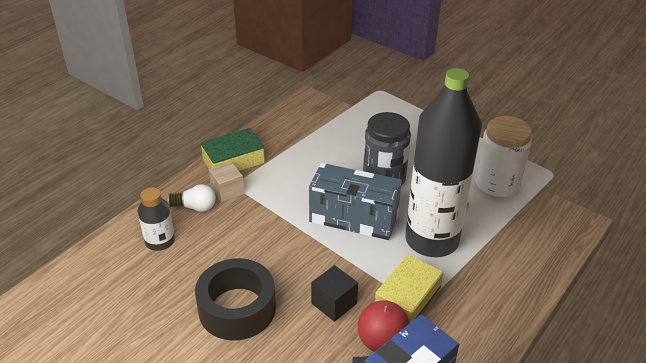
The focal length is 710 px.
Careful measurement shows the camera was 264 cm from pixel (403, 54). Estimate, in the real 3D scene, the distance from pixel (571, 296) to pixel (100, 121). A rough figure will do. Roughly 153 cm
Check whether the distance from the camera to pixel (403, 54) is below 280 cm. Yes
